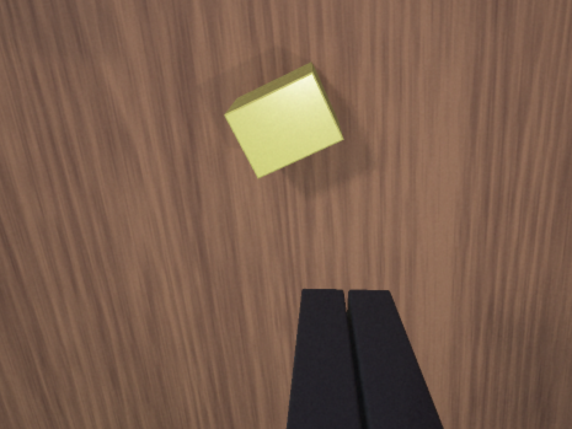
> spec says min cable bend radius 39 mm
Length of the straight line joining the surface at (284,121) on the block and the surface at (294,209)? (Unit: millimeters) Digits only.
108
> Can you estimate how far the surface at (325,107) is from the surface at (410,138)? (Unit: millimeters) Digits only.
100
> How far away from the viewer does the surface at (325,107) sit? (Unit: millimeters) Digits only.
310
